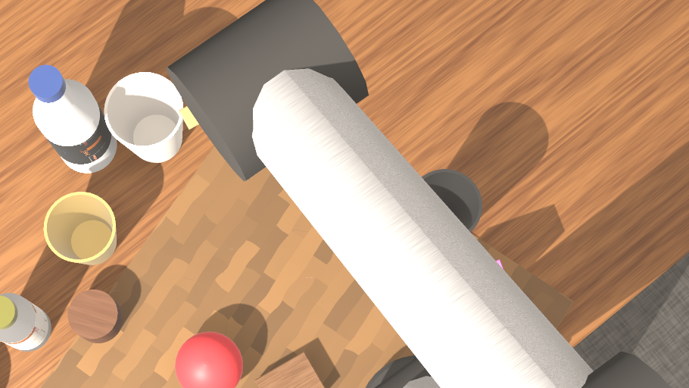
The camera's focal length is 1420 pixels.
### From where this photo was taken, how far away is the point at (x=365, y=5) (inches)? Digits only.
59.5

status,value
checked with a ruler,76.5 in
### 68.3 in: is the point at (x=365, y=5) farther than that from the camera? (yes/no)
yes

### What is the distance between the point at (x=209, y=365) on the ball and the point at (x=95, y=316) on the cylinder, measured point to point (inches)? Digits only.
6.5

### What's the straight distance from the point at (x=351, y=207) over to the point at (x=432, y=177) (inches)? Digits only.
27.6

